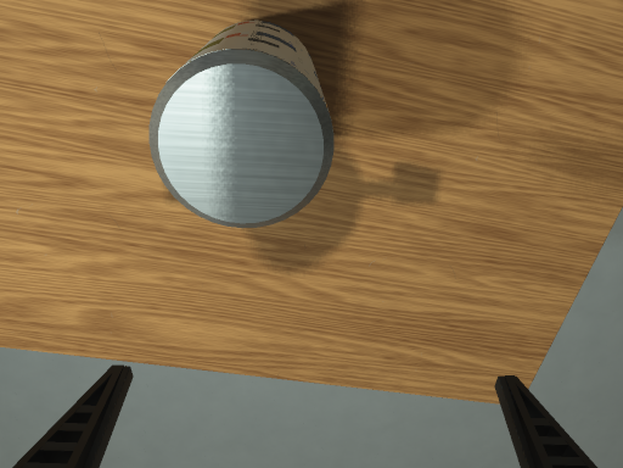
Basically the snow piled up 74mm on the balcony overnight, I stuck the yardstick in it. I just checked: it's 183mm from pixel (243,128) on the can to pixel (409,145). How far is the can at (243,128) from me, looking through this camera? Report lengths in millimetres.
202mm
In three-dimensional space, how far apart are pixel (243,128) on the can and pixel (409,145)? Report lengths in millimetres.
183mm
